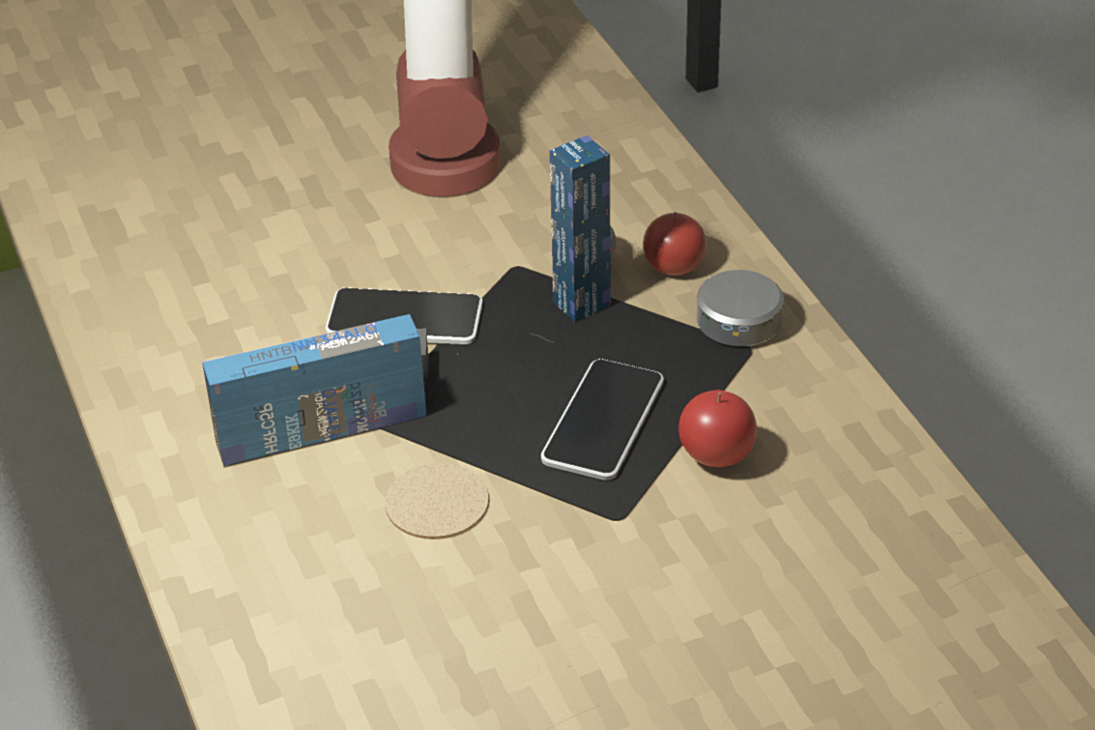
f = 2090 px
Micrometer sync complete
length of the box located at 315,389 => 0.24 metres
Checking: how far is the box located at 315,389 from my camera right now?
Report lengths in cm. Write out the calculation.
Actual size = 24.0 cm (given)
Opposite edges: (211, 414), (421, 365)
Size in the image = sqrt((421 - 211)^2 + (414 - 365)^2) = 216 px
Distance = focal length * actual size / size in the image = 2090 * 24.0 / 216 = 232.2 cm
